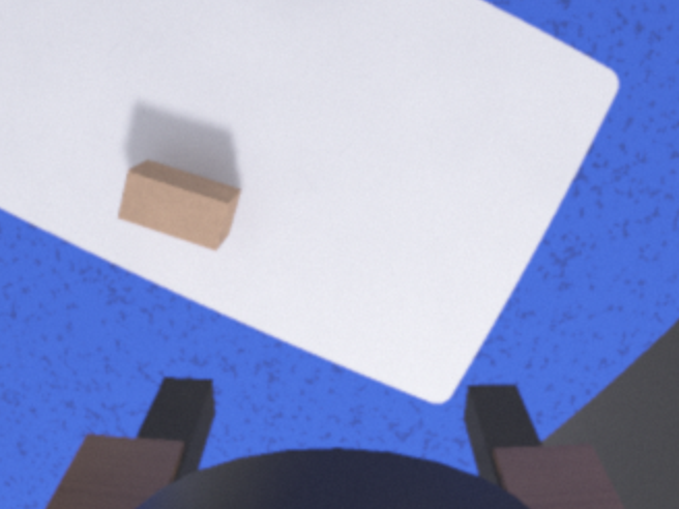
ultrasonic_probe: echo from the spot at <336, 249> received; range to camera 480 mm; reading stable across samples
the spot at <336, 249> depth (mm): 480
